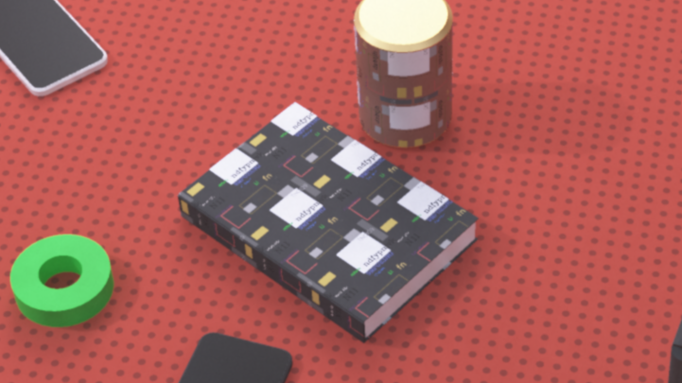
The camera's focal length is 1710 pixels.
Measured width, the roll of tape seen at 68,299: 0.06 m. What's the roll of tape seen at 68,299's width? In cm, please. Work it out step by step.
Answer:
Actual span = 6.0 cm (given)
There's nothing to calculate: the width is 6.0 cm.
